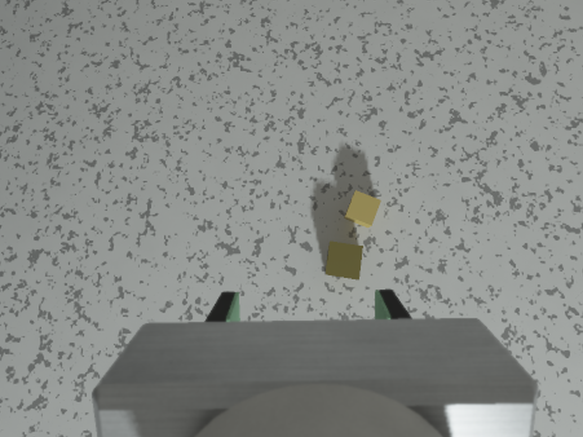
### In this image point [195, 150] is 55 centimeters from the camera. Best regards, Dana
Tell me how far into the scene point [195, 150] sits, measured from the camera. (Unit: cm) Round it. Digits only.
55

